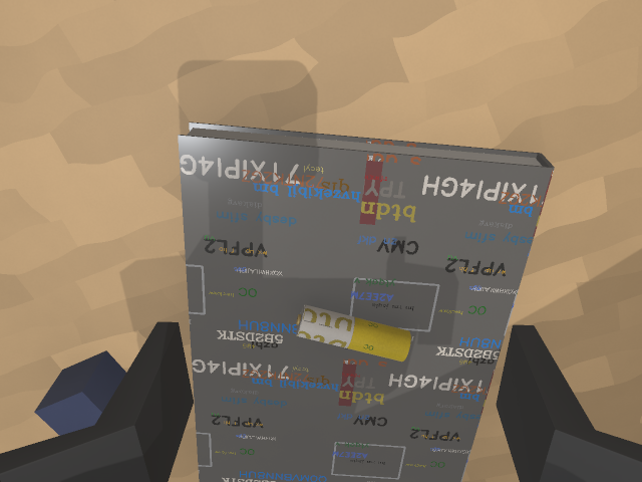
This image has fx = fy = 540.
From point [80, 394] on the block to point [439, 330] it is 172 millimeters.
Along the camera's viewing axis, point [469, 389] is 265 millimeters out.
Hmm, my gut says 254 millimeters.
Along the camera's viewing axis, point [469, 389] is 265 millimeters out.
